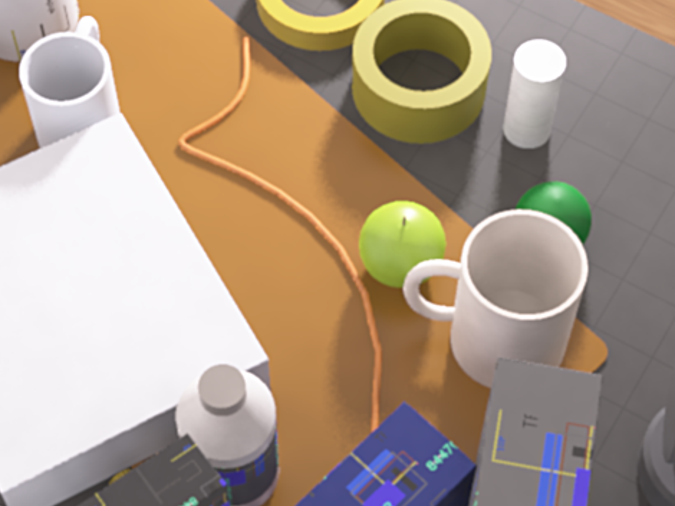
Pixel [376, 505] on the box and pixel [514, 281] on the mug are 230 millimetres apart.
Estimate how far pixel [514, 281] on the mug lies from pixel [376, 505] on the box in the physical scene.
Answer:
230 millimetres
